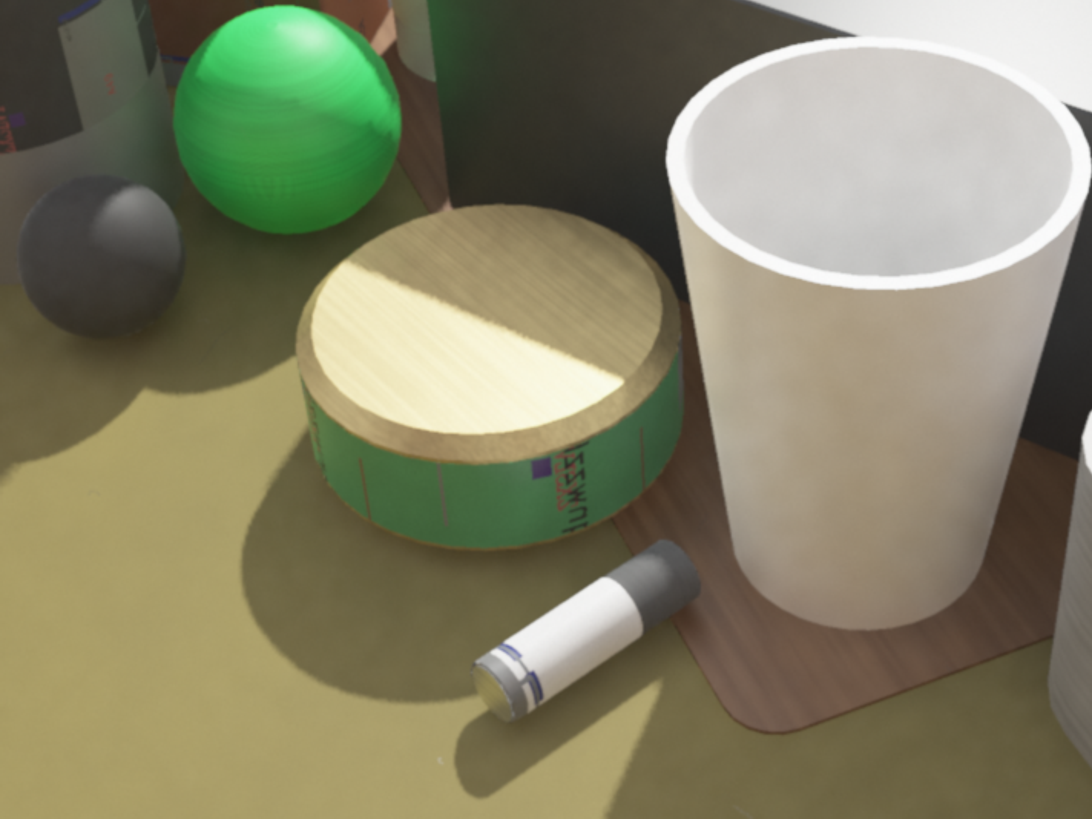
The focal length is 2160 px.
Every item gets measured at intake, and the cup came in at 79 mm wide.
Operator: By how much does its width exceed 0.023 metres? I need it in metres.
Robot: 0.056
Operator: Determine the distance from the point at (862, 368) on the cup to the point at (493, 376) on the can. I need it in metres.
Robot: 0.115
